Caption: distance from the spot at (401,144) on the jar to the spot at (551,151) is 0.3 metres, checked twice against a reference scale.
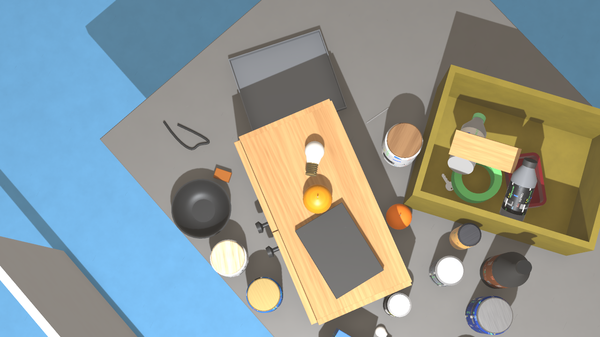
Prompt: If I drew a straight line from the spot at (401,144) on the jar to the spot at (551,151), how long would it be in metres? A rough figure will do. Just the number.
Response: 0.3

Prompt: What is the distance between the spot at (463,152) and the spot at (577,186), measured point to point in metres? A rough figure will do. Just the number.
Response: 0.3

